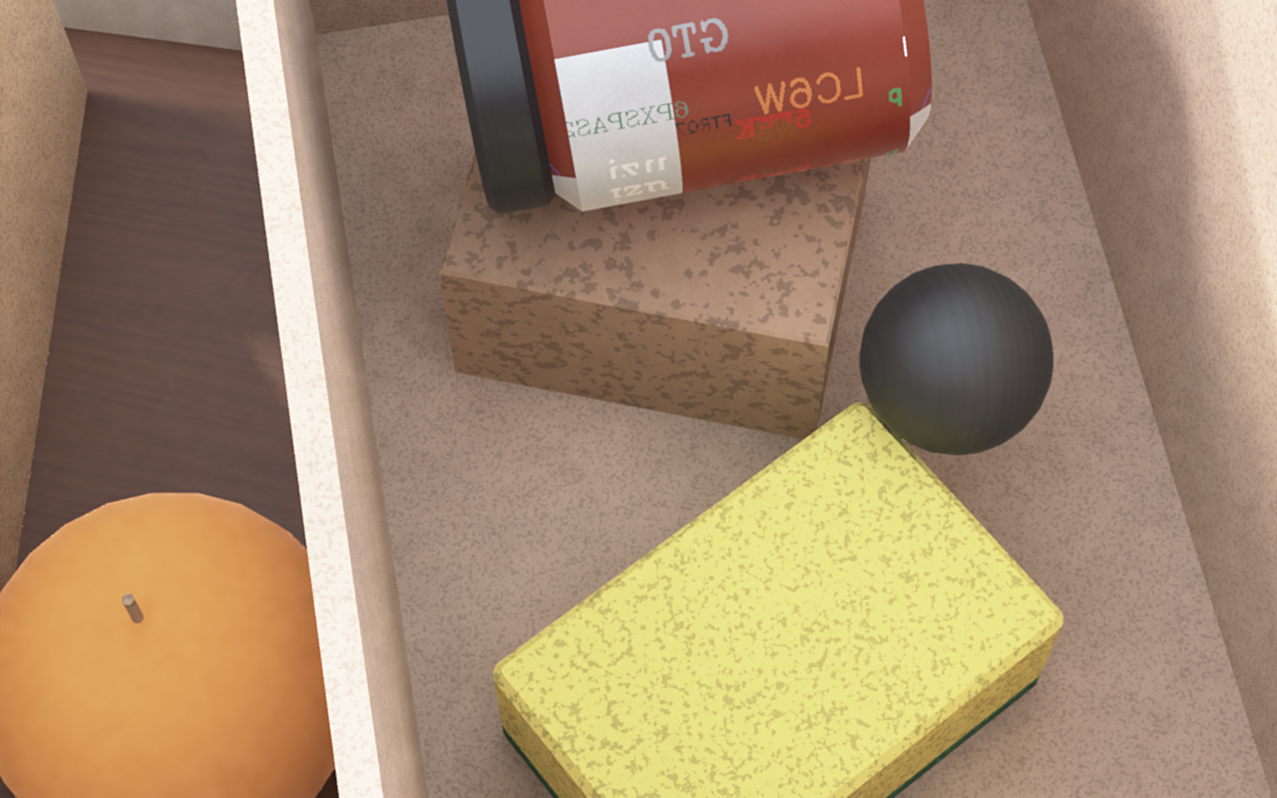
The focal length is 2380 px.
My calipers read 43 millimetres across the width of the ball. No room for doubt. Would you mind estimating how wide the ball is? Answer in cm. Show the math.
Actual span ≈ 4.3 cm (as stated)
So the width is 4.3 cm.
